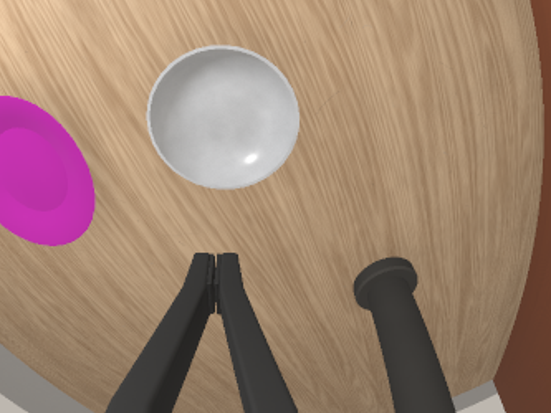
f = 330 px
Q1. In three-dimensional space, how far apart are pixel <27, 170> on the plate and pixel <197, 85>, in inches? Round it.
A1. Approx. 9 inches

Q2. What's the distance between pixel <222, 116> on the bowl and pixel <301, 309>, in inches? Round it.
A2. Approx. 12 inches

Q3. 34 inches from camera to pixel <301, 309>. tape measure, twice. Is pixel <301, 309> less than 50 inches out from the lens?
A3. Yes

